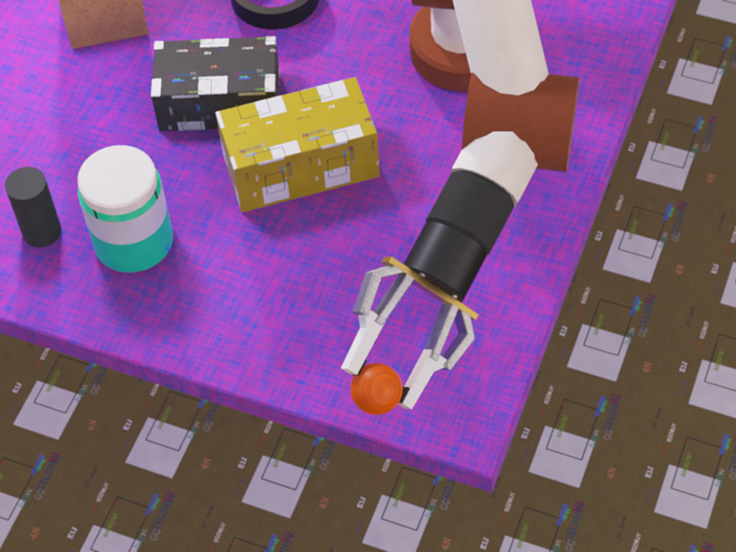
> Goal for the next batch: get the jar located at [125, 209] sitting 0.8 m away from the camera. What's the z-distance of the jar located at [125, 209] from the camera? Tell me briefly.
The range from the camera to the jar located at [125, 209] is 1.51 m.
